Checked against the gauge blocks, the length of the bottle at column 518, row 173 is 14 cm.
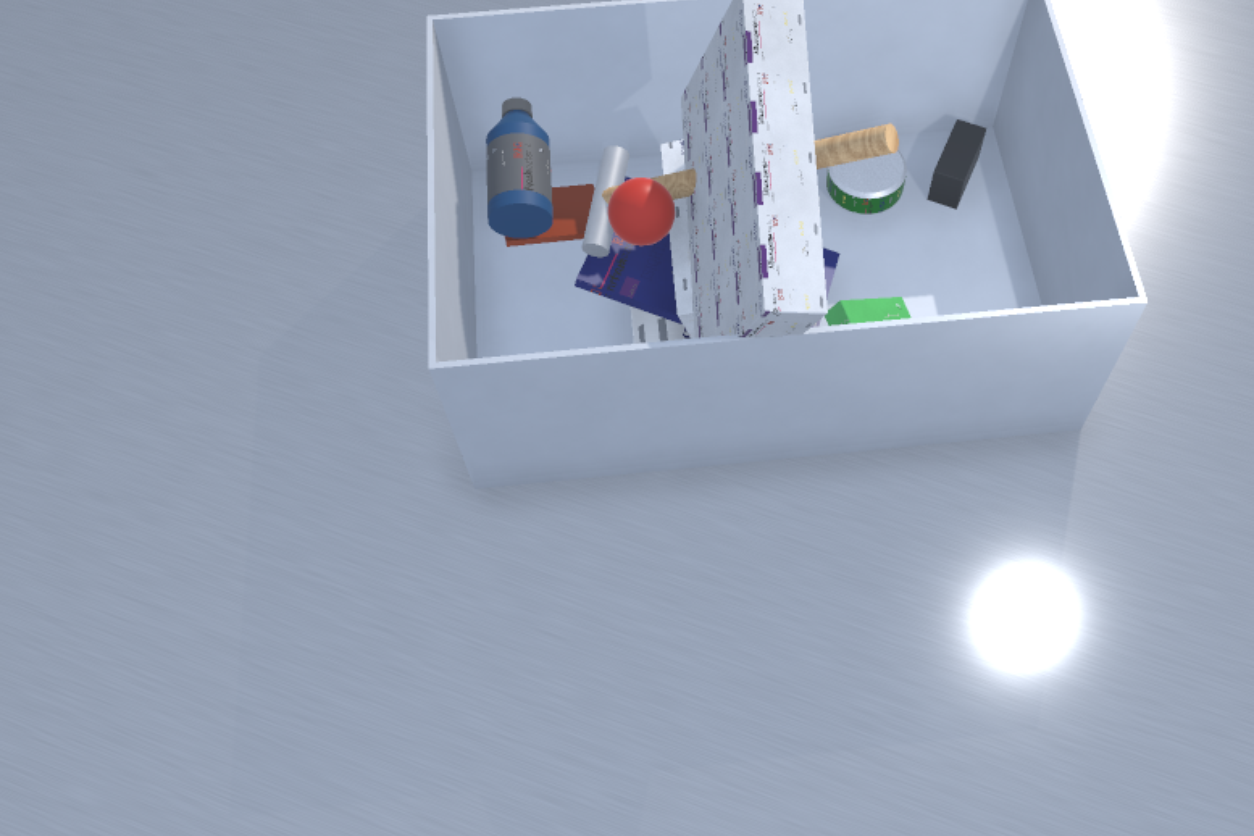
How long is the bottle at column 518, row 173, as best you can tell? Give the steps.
True span = 14.0 cm (as stated)
So the length is 14.0 cm.
